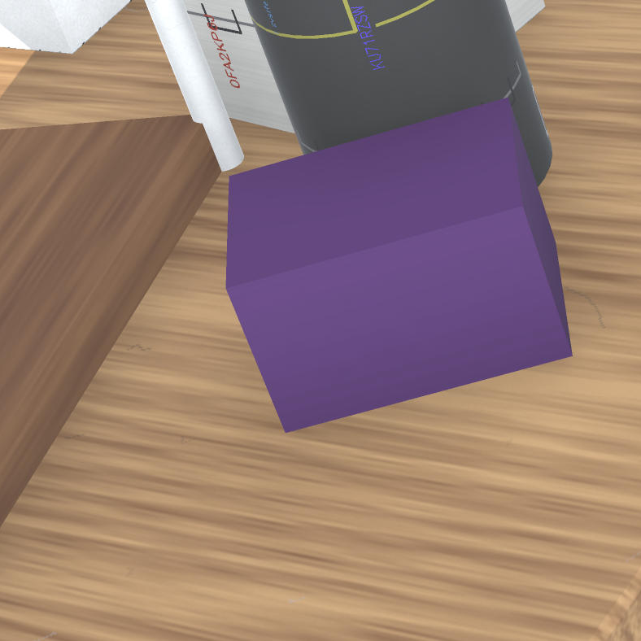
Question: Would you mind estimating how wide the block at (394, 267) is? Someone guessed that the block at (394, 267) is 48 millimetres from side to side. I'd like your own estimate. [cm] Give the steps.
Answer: Depth: about 65.8 cm
Edge pixels: (235, 312), (549, 223)
Size in the image = sqrt((549 - 235)^2 + (312 - 223)^2) = 326 px
Focal length: about 2830 px
True size = depth * size in the image / focal length = 65.8 * 326 / 2830 = 7.6 cm
